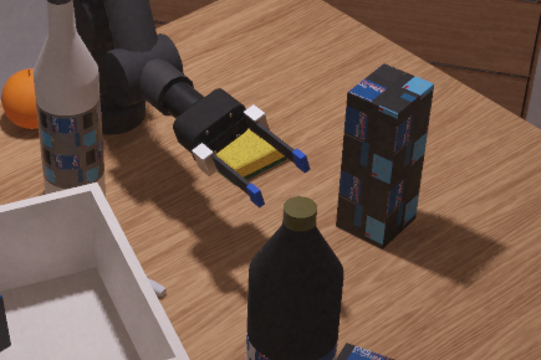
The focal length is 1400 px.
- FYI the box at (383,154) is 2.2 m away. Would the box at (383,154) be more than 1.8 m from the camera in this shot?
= Yep
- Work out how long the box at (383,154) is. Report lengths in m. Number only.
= 0.3
